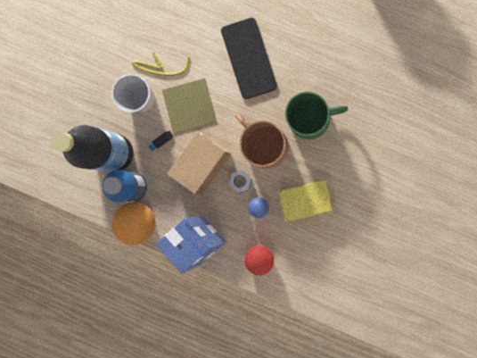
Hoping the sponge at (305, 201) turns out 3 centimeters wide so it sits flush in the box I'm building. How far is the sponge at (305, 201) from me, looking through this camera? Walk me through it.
True size ≈ 5.8 cm
Edges: (302, 186), (308, 215)
Size in pixels = √((308 - 302)² + (215 - 186)²) = 30 px
Focal length ≈ 800 px
Distance from the camera = focal length × true size / size in pixels = 800 × 5.8 / 30 = 154.7 cm
